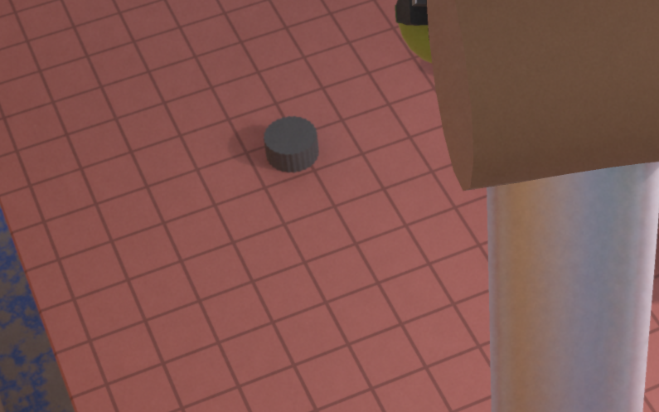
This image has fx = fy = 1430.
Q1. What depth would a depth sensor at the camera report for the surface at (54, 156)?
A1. about 125.1 cm

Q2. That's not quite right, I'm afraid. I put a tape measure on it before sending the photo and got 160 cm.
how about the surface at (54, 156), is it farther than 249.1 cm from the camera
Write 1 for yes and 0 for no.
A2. 0

